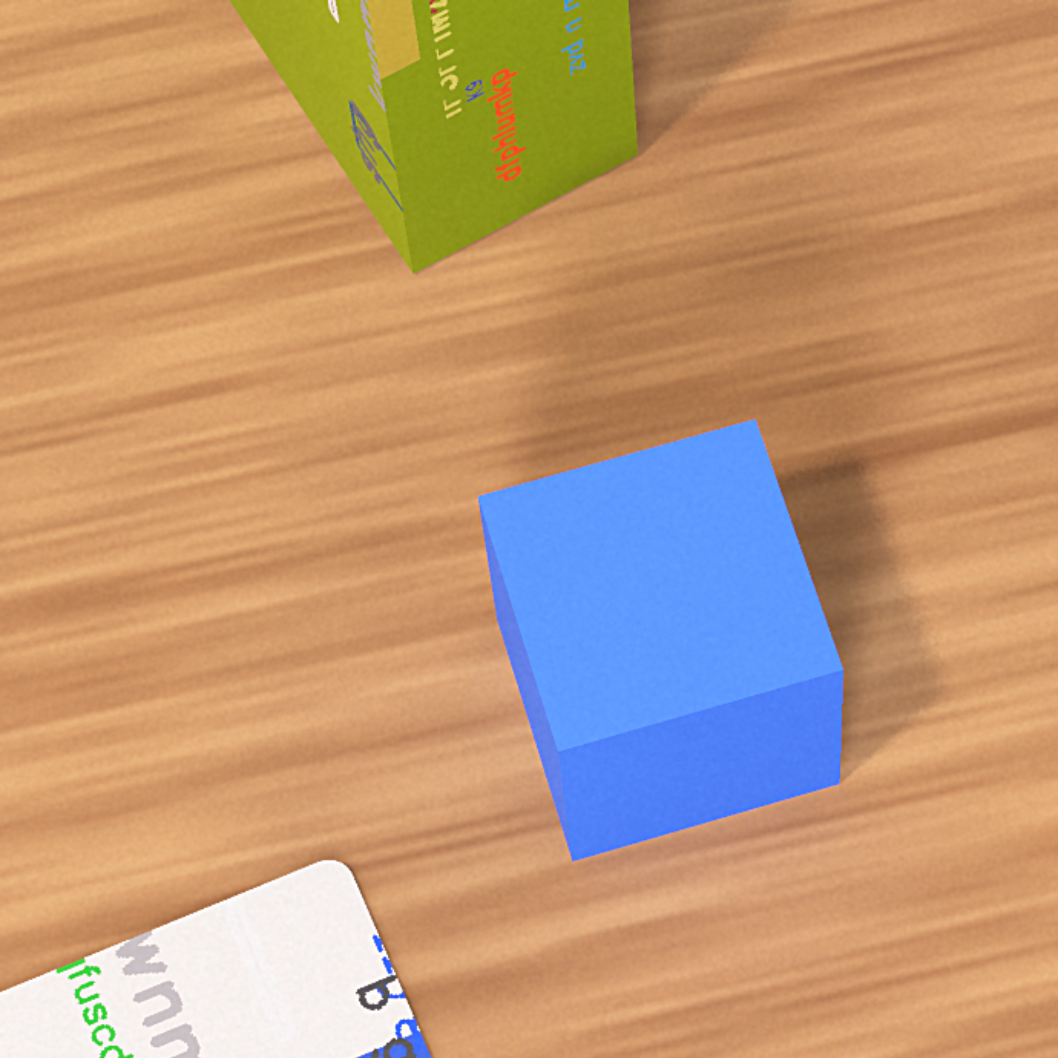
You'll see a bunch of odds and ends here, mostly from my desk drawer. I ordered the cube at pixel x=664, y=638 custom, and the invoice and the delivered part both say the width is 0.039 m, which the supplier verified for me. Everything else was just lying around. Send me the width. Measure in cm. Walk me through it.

True size = 3.9 cm (your figure)
No estimate is needed, so the answer is 3.9 cm.
